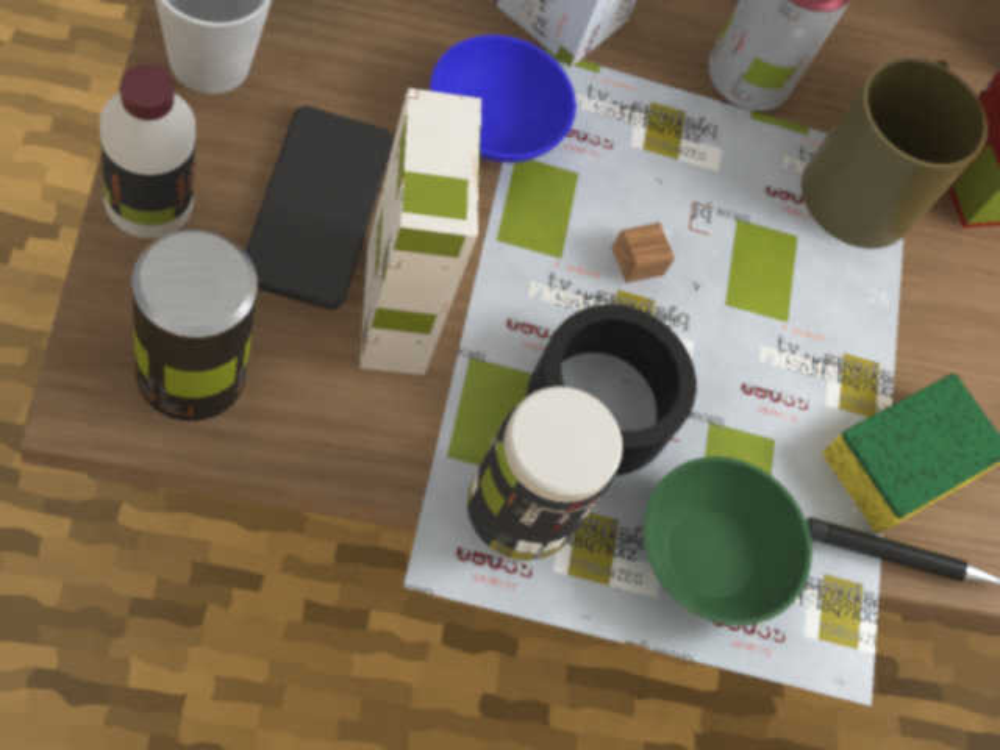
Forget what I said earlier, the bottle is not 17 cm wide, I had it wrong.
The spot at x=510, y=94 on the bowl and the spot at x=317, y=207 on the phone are 17.2 cm apart.
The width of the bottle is 5.3 cm.
